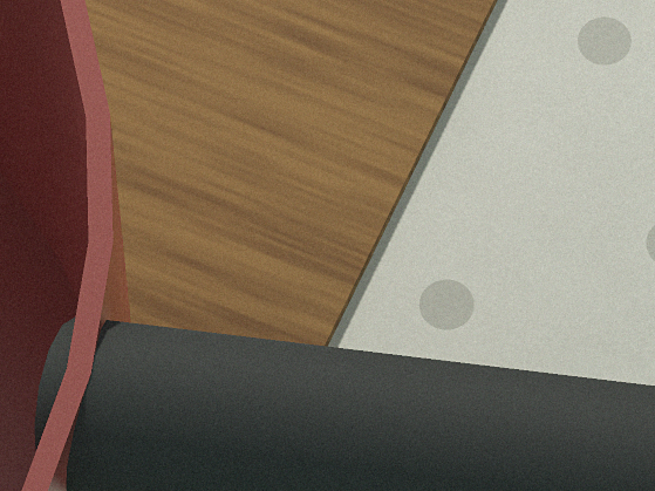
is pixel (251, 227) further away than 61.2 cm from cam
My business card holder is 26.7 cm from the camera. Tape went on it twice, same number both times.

Yes

